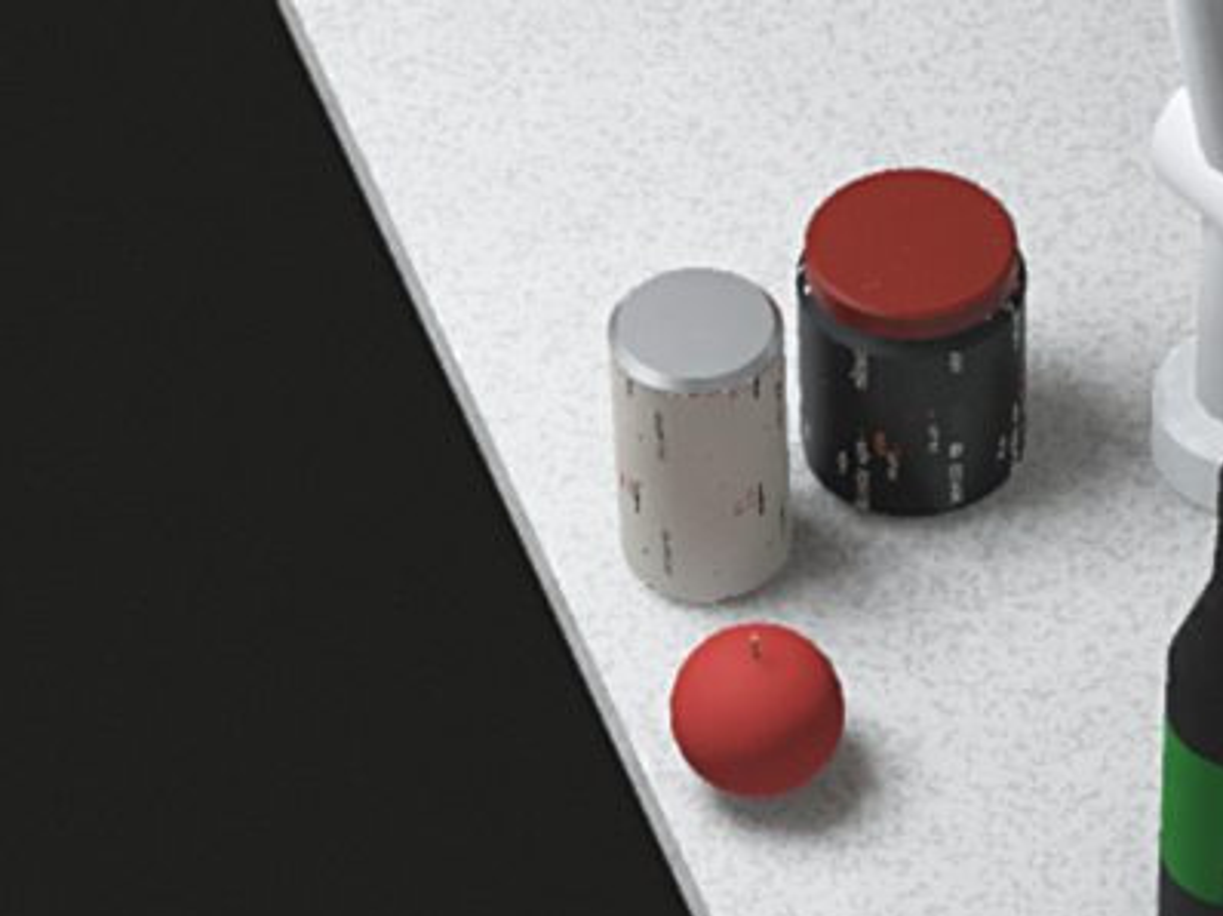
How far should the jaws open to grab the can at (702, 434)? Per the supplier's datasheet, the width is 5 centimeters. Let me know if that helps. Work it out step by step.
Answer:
Actual size ≈ 5.0 cm (from the question)
Answer: 5.0 cm
